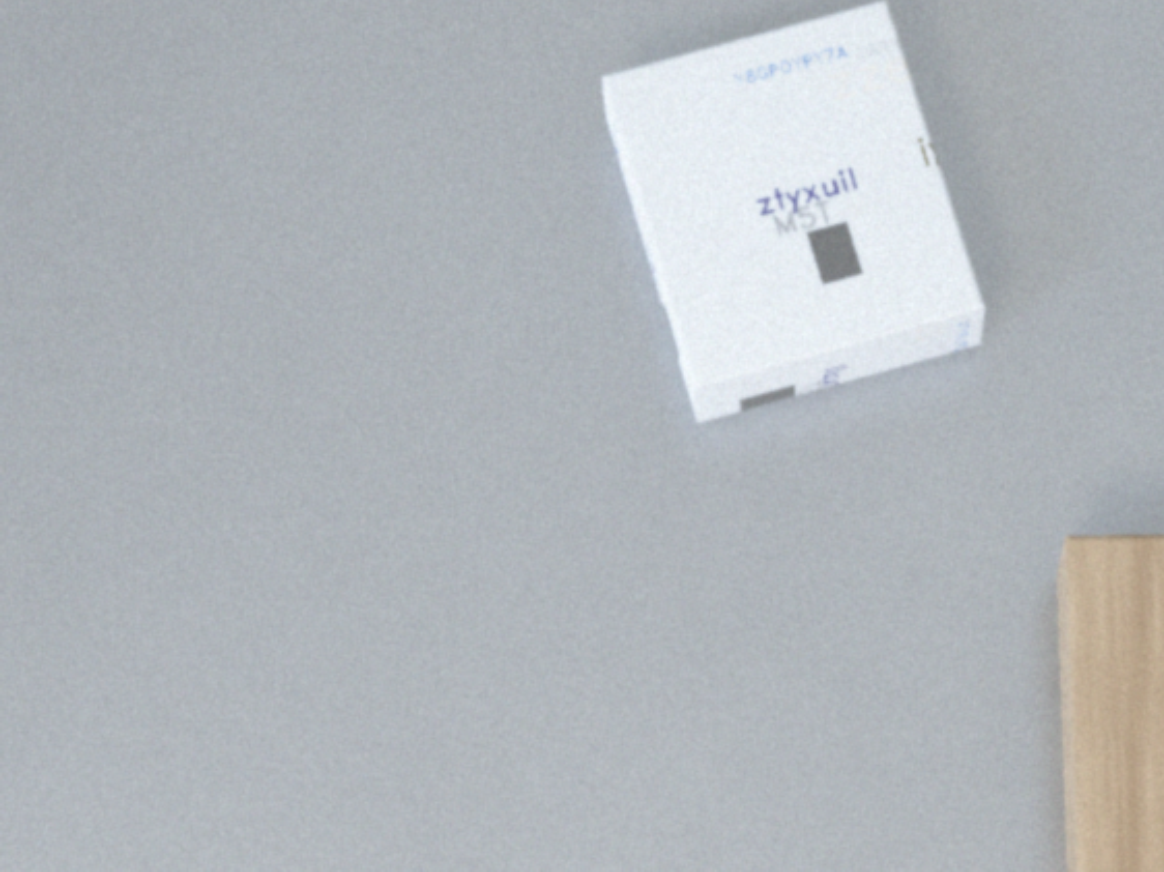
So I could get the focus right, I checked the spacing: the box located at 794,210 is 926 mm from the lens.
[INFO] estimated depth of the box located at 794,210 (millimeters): 926
